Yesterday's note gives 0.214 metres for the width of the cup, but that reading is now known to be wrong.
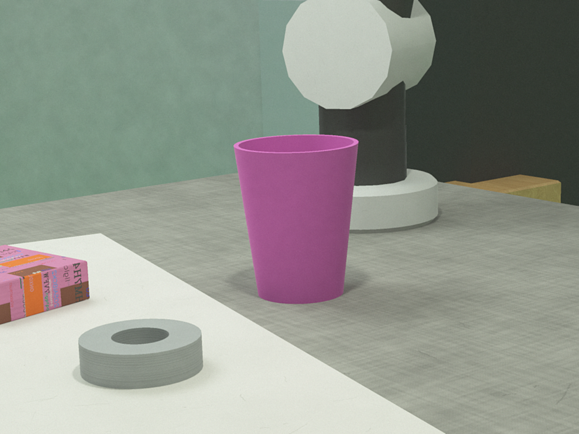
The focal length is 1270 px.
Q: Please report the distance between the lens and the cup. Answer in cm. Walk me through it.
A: True size ≈ 6.8 cm
Endpoints: (246, 221), (350, 217)
Size in pixels = √((350 - 246)² + (221 - 217)²) = 104 px
Distance from the camera = focal length · true size / size in pixels = 1270 · 6.8 / 104 = 83.0 cm
